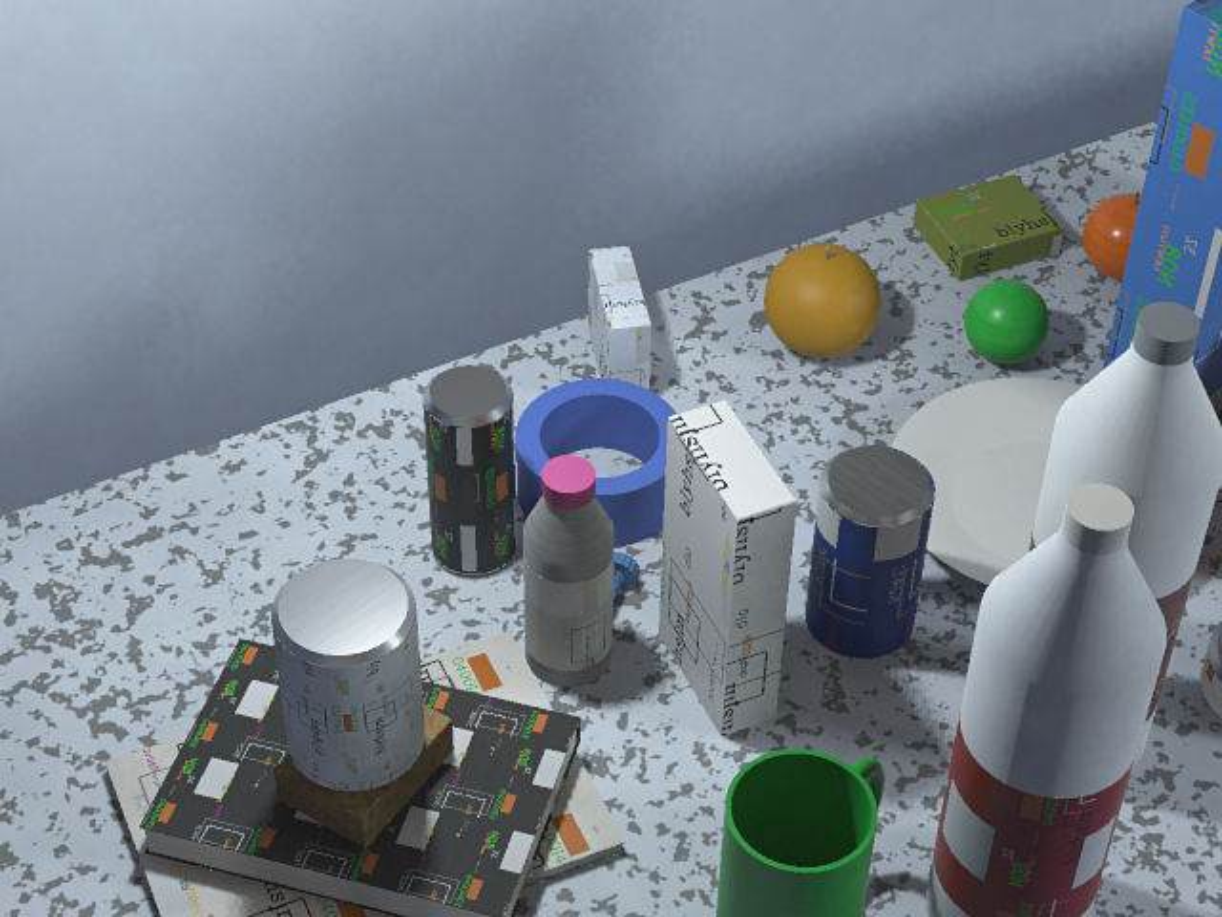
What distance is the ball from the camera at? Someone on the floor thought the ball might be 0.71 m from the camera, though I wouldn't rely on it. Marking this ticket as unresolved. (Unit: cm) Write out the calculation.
True size: about 5.4 cm
Opposite edges: (977, 351), (1035, 293)
Size in the image = sqrt((1035 - 977)^2 + (351 - 293)^2) = 82 px
Focal length: about 2270 px
Distance = focal length * true size / size in the image = 2270 * 5.4 / 82 = 149.5 cm
